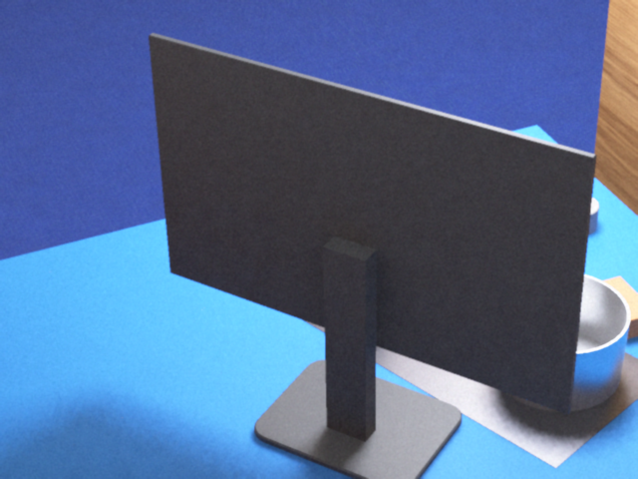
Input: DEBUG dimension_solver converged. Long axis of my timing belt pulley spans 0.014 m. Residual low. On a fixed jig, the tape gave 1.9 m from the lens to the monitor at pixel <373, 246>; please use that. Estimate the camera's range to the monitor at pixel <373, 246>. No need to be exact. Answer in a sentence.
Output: No need to estimate: it's 1.9 m.
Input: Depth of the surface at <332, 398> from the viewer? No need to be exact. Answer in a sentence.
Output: The depth is 2 m.
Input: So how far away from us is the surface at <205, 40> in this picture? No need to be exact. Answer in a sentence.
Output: That's 4.7 m.
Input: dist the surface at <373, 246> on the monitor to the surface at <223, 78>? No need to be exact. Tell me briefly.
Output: 0.3 m
